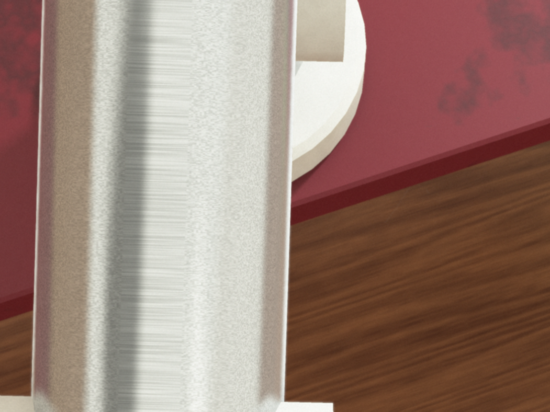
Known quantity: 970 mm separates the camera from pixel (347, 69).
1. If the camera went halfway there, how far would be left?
485 mm
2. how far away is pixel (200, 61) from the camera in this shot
roughly 608 mm
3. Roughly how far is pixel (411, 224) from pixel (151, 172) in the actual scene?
roughly 1380 mm
